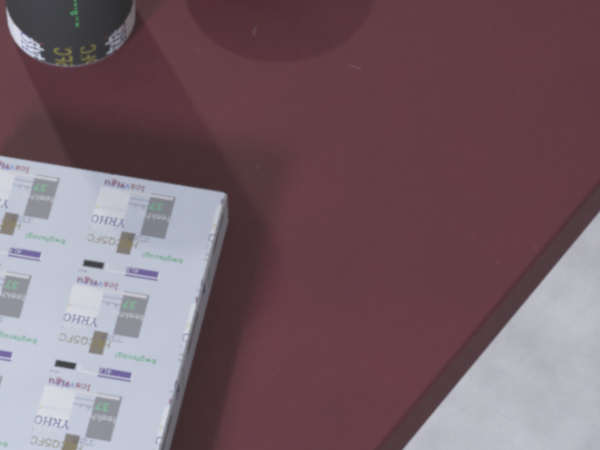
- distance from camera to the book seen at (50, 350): 1.8 metres
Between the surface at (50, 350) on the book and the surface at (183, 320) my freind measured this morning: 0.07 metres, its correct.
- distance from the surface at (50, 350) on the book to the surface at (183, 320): 0.07 metres
